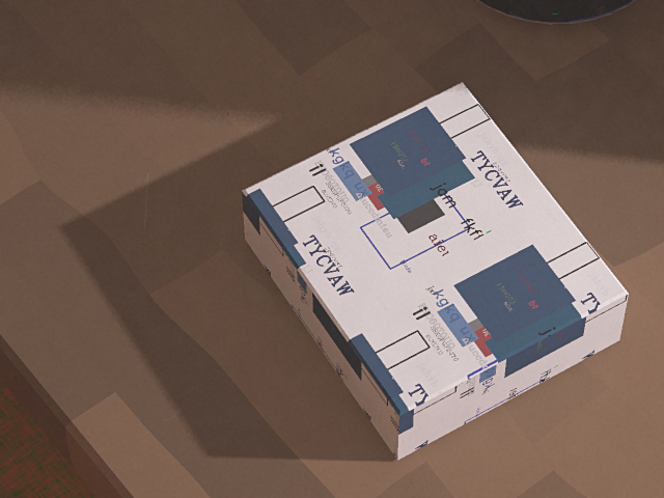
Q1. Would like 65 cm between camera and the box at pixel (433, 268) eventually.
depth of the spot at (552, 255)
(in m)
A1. about 0.63 meters

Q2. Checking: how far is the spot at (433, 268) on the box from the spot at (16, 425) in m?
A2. about 0.744 meters

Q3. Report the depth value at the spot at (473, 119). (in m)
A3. about 0.655 meters

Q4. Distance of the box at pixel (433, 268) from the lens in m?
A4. about 0.628 meters

